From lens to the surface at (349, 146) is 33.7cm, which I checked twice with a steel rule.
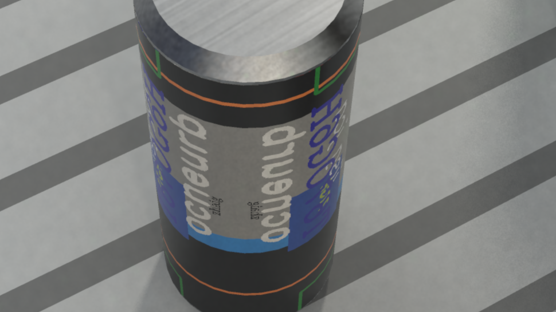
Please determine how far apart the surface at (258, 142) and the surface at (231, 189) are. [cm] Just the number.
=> 1.9
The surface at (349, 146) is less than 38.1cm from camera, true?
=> Yes.
